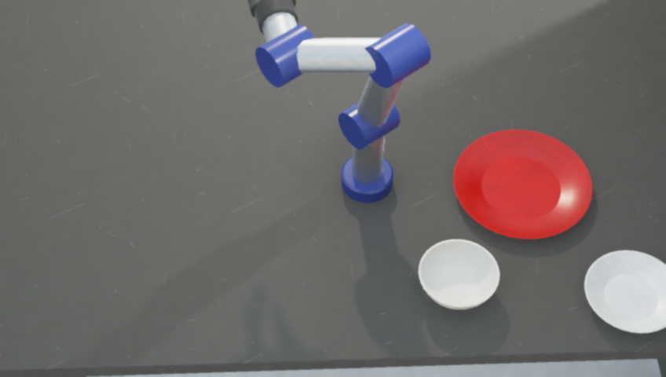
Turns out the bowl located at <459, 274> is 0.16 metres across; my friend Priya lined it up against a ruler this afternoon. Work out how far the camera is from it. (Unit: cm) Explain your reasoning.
Actual span = 16.0 cm (your figure)
Opposite edges: (419, 274), (499, 274)
Apparent span = 499 - 419 = 80 px
Focal length ≈ 1120 px
Depth = focal length · actual span / apparent span = 1120 · 16.0 / 80 = 224.0 cm
